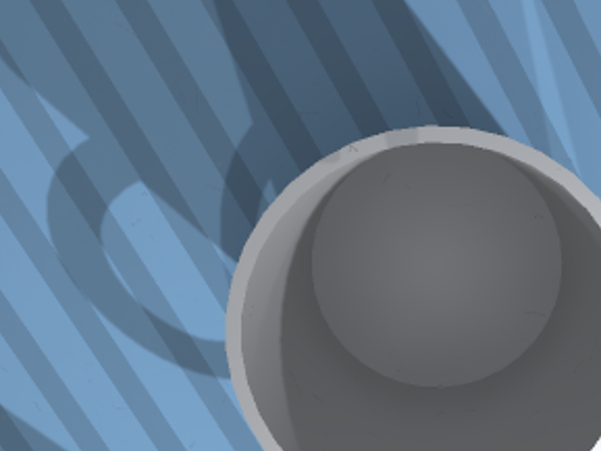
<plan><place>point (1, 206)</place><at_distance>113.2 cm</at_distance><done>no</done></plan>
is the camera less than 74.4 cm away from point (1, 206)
yes
